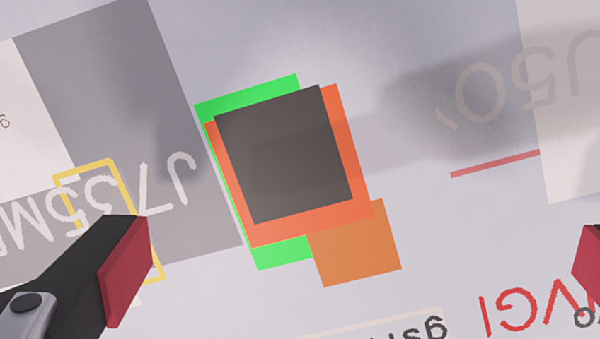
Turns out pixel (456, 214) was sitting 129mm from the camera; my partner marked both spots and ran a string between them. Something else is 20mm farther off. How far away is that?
149mm.
